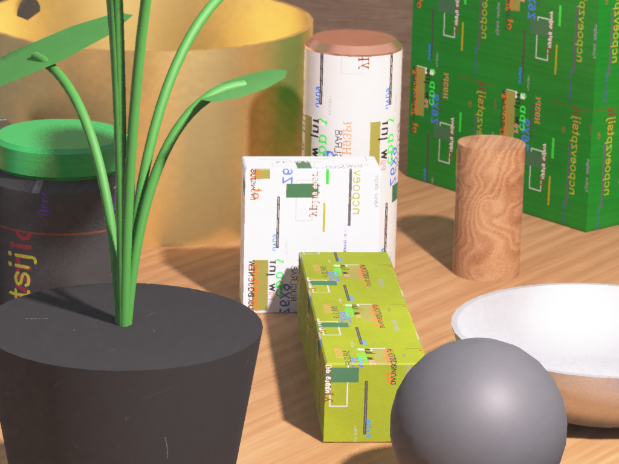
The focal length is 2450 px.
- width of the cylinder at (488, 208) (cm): 3.7
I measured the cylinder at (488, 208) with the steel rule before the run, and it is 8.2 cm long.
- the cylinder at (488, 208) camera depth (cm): 134.6
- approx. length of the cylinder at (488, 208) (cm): 8.2
